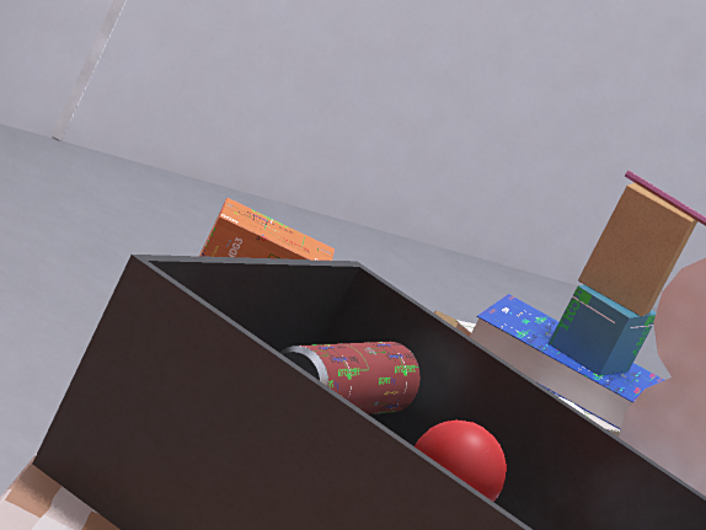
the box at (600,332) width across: 0.07 m.
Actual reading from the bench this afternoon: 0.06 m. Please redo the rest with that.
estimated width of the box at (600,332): 0.06 m.
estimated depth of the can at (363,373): 2.16 m.
